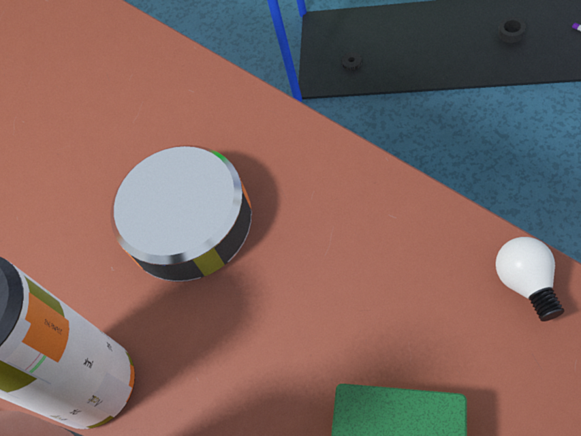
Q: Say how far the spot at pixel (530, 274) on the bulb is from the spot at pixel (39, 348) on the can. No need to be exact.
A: 25 cm.
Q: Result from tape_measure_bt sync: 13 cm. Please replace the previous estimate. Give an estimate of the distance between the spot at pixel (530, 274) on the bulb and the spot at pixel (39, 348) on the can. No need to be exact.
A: 13 cm.
